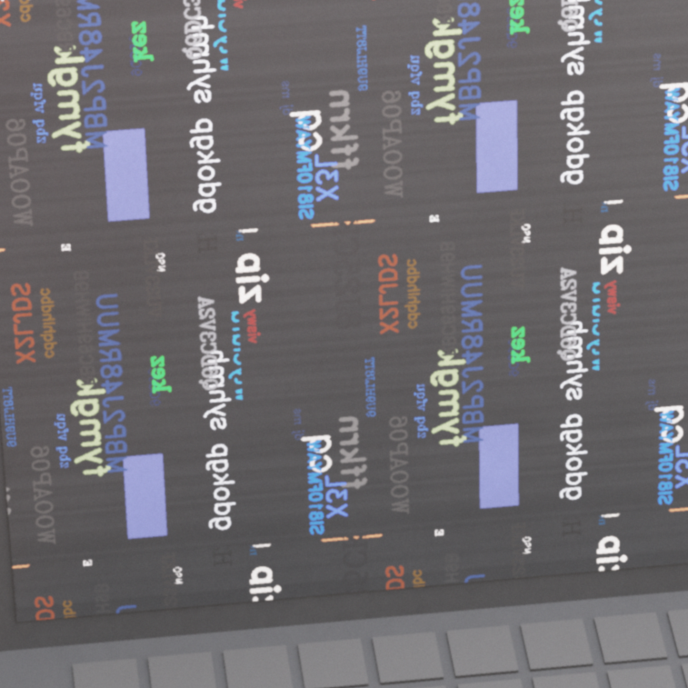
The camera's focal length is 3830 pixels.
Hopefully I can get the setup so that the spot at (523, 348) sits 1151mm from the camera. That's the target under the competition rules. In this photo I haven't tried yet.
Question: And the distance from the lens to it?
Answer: Around 944mm.

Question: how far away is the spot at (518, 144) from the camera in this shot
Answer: Its depth is about 917mm.

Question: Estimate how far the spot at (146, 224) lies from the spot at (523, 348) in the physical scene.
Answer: 100mm

